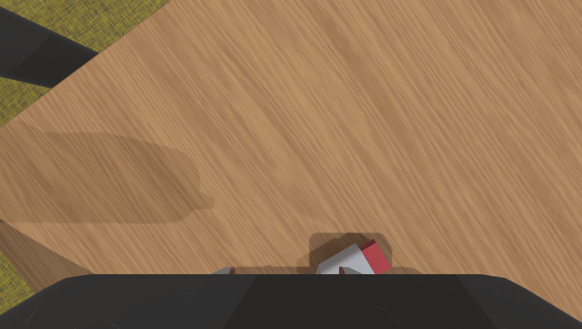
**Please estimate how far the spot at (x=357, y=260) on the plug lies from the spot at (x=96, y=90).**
9.1 inches

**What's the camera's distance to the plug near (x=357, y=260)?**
About 9 inches from the camera.

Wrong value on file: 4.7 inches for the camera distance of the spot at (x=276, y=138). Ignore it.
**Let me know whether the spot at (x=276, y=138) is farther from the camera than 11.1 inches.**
no

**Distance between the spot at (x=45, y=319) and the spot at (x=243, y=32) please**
~8.4 inches

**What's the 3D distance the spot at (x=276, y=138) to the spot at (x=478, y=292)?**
My estimate is 7 inches.

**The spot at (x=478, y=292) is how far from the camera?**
The camera is 3.2 inches from the spot at (x=478, y=292).

